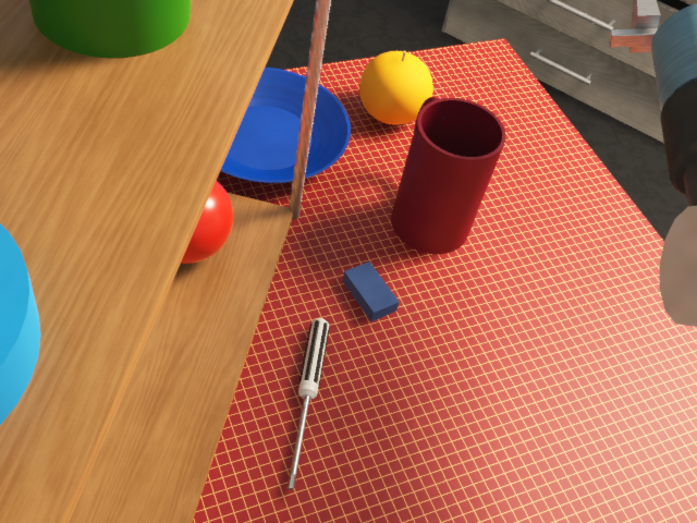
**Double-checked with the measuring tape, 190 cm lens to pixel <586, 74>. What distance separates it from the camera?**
190 cm

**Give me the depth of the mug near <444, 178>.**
~65.2 cm

